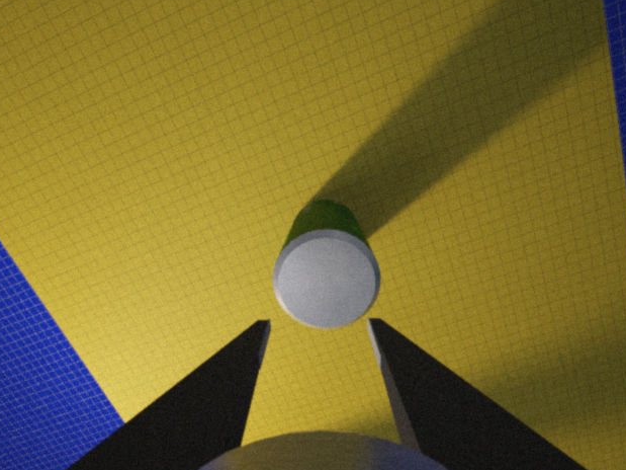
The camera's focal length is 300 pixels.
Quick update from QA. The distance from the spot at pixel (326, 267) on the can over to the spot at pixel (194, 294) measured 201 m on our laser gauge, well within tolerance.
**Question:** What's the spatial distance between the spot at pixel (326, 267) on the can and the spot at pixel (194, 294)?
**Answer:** 201 m can't be right. It looks like about 201 millimeters.

